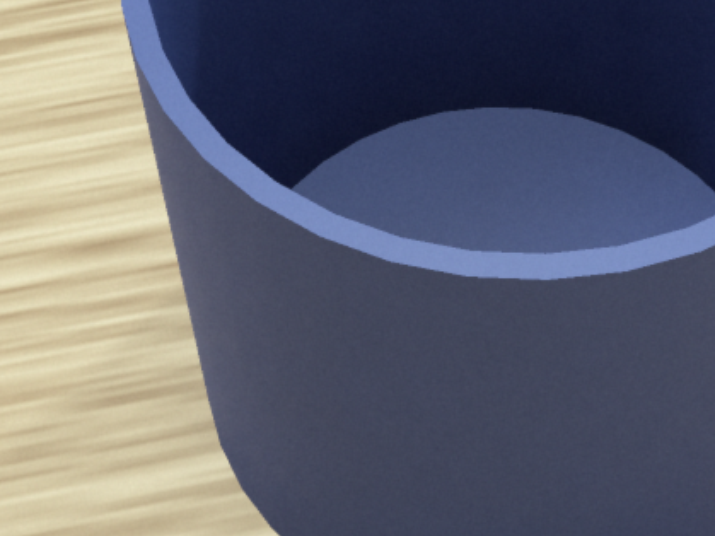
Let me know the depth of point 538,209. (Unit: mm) 296 mm
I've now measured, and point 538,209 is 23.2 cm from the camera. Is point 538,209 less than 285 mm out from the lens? yes
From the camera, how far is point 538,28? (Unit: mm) 227 mm
